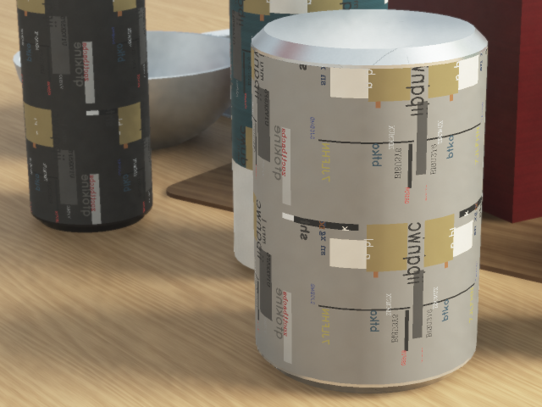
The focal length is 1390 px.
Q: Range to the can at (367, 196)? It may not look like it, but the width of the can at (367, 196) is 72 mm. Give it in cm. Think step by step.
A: Physical size ≈ 7.2 cm (your figure)
Opposite edges: (253, 201), (481, 201)
Size in the image = 481 - 253 = 228 px
Distance = focal length × physical size / size in the image = 1390 × 7.2 / 228 = 43.9 cm
